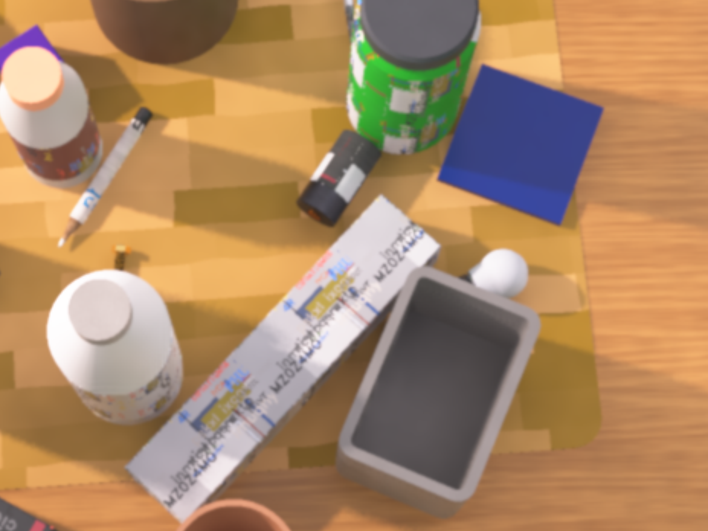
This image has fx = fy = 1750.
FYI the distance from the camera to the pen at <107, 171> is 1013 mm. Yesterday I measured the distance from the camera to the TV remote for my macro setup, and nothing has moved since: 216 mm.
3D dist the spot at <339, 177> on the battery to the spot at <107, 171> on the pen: 136 mm
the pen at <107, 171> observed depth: 1013 mm
